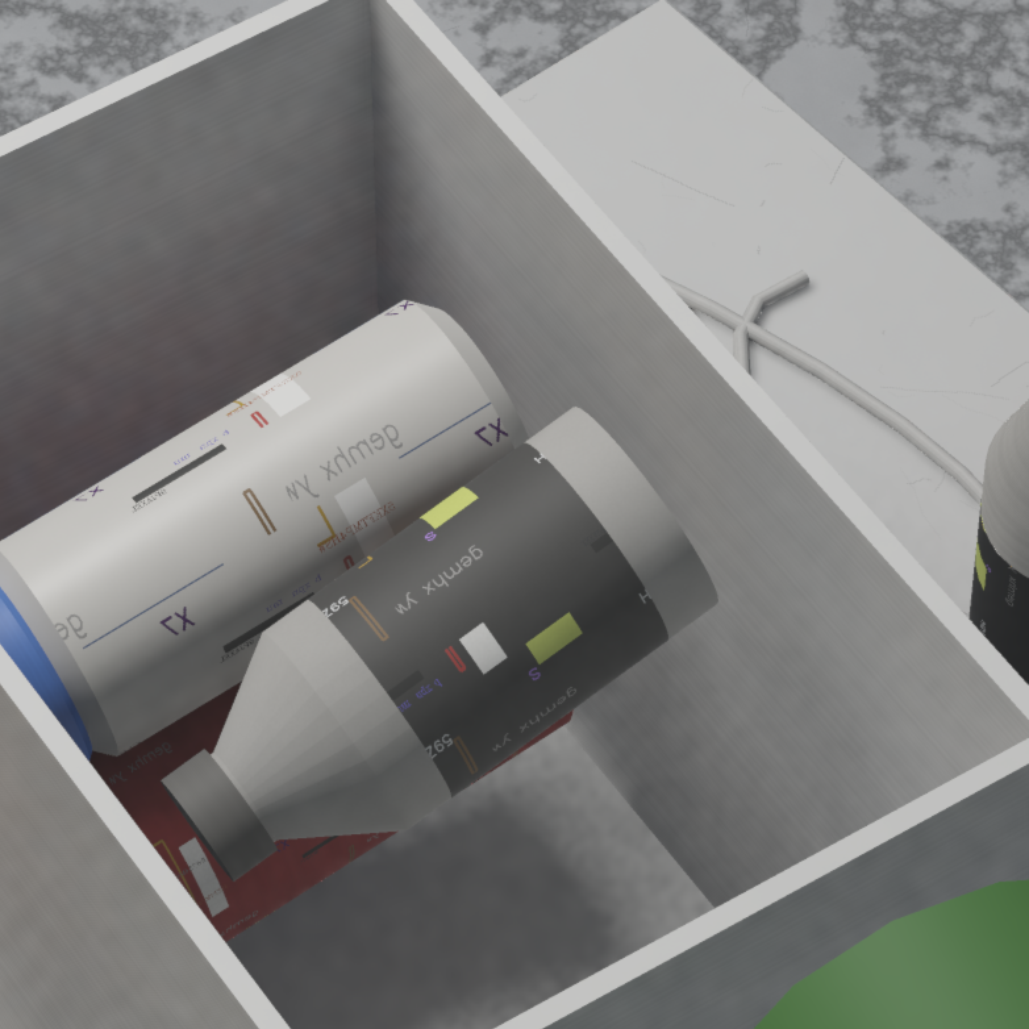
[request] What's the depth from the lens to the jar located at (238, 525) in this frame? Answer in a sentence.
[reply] The distance from the camera to the jar located at (238, 525) is 1.42 m.
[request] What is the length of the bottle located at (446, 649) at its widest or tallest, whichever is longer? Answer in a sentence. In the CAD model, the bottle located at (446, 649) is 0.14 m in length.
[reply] The true length of the bottle located at (446, 649), not its pixel size, is 0.14 m.
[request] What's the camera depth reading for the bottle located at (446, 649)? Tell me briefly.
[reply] The depth of the bottle located at (446, 649) is 1.39 m.
